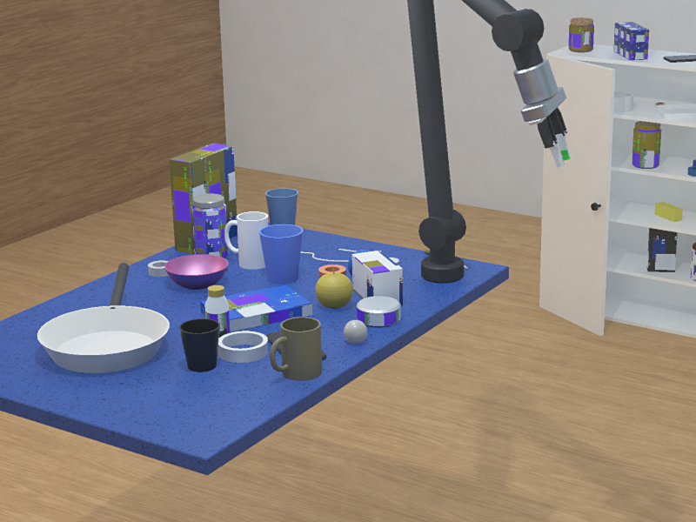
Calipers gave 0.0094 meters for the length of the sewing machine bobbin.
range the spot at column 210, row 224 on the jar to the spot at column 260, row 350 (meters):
0.56
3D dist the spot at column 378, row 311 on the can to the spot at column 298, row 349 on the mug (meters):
0.28
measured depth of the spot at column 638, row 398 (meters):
4.1
